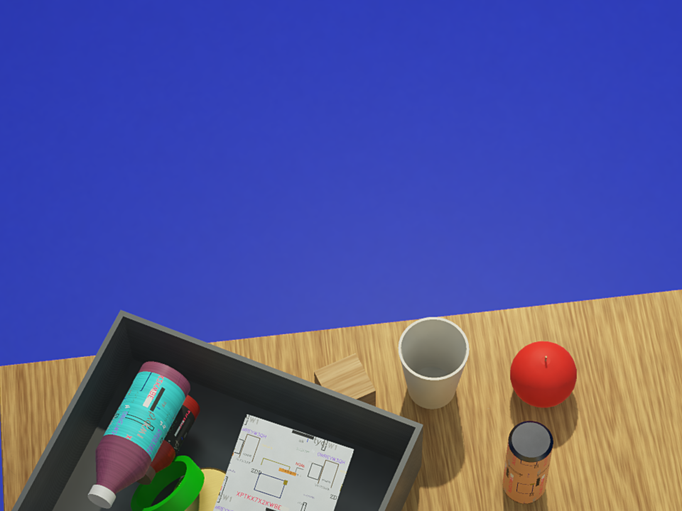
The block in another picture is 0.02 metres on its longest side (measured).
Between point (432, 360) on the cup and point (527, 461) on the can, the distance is 0.24 metres.
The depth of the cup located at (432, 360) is 2.59 metres.
